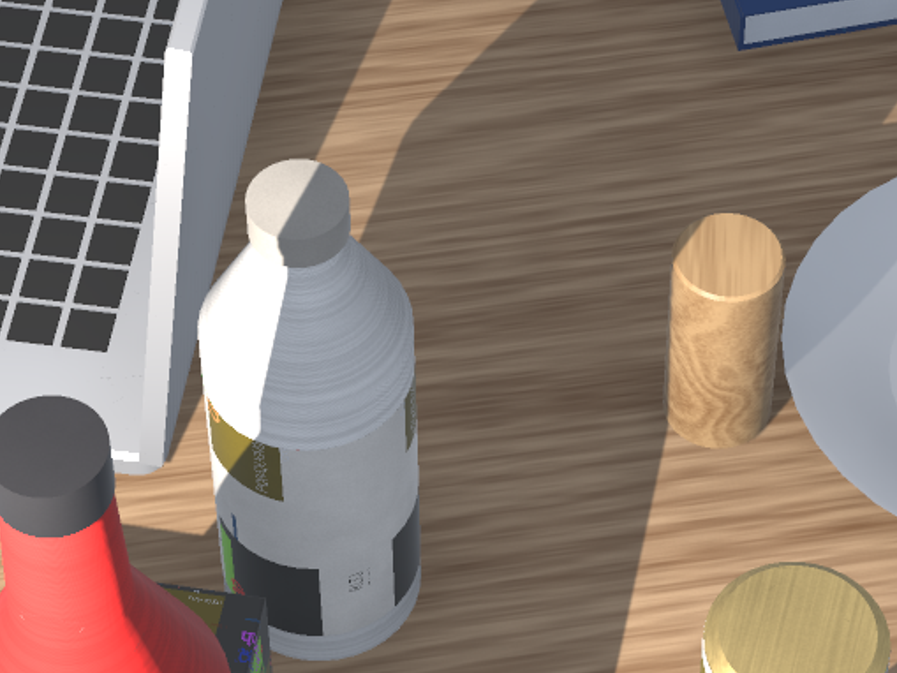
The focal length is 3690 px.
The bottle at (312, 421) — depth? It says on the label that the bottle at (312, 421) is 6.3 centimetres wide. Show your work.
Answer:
True size = 6.3 cm (from the question)
Edge pixels: (206, 419), (415, 400)
Size in the image = √((415 − 206)² + (419 − 400)²) = 210 px
Distance = focal length × true size ÷ size in the image = 3690 × 6.3 ÷ 210 = 110.7 cm
